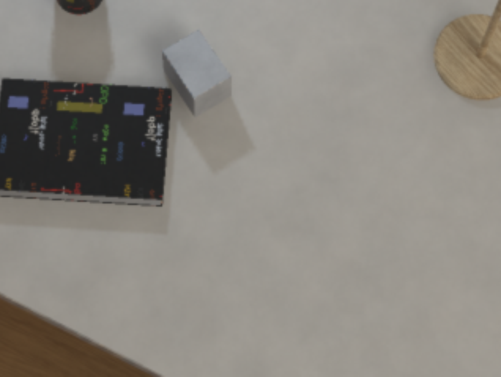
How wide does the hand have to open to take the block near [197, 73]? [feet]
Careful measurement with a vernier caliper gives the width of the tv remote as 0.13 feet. 0.2
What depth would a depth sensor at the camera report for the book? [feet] 6
